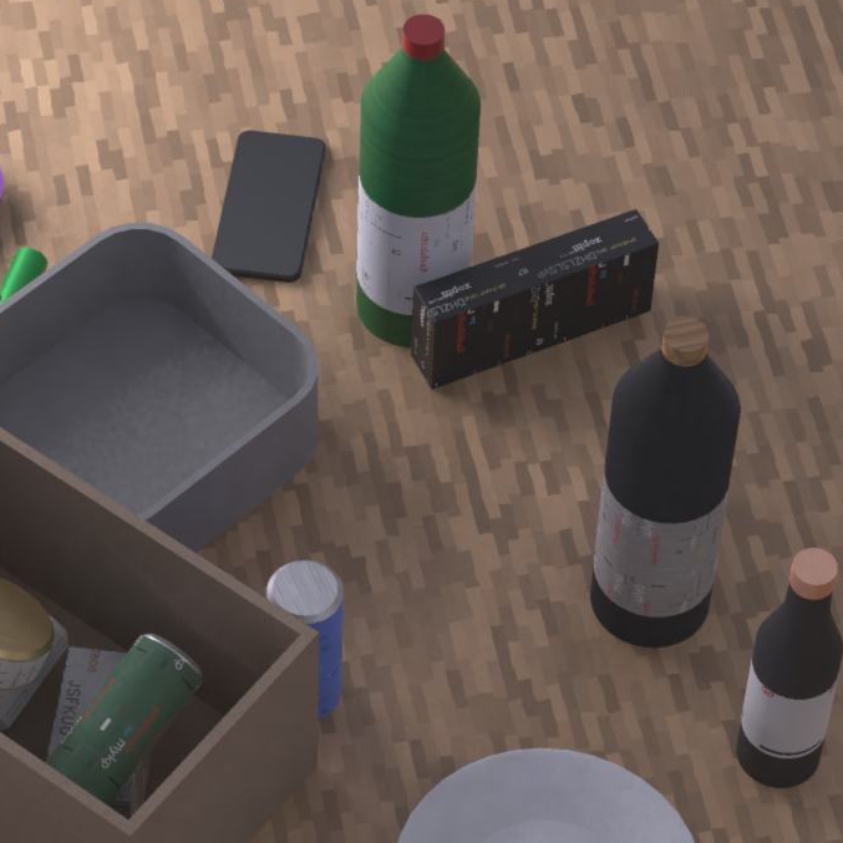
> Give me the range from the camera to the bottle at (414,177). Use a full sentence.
The bottle at (414,177) has a depth from the camera of 2.66 meters.
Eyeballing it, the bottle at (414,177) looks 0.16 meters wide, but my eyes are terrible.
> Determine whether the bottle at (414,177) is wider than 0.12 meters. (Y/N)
N
